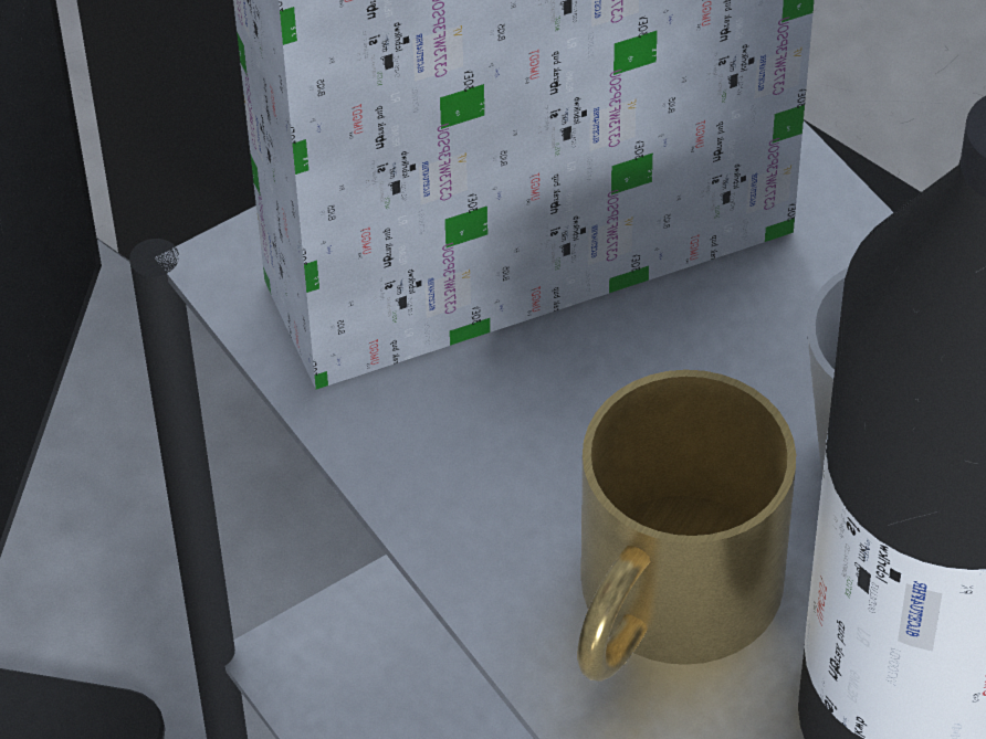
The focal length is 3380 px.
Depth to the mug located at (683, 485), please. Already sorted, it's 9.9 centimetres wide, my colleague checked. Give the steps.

Real size ≈ 9.9 cm (given)
Endpoints: (581, 524), (788, 529)
Size in the image = √((788 − 581)² + (529 − 524)²) = 207 px
Depth = focal length × real size / size in the image = 3380 × 9.9 / 207 = 161.7 cm
